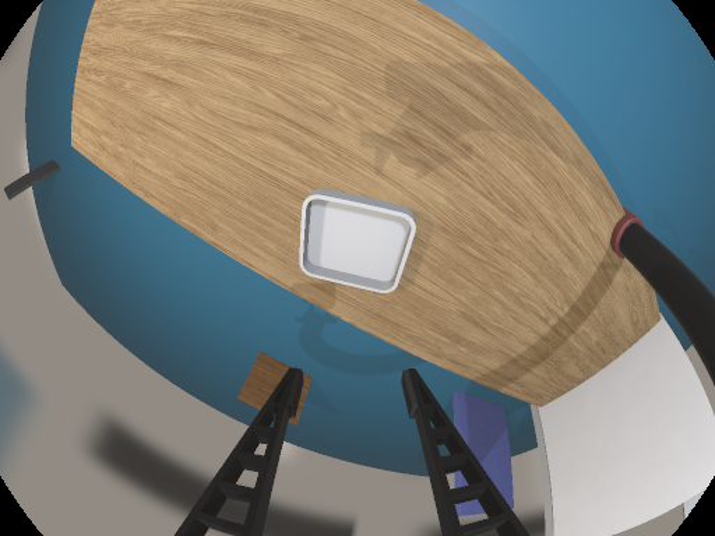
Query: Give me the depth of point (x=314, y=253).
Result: 44.7 centimetres.
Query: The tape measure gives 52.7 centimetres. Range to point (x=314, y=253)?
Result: 52.7 centimetres.
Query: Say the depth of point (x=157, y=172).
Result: 46.6 centimetres from the camera.
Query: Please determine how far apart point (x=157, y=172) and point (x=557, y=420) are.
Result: I get 159.4 centimetres.
